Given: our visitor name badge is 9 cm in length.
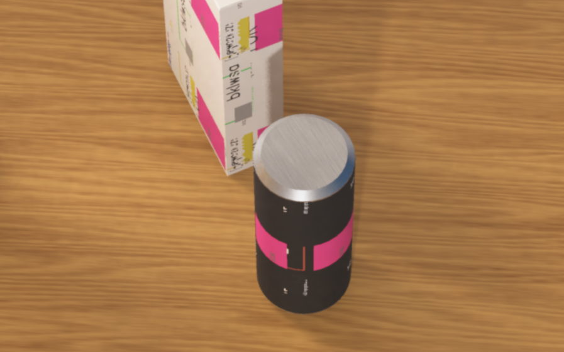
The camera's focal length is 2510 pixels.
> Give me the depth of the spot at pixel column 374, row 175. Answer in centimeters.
145 cm
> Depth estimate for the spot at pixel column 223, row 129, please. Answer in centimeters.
141 cm
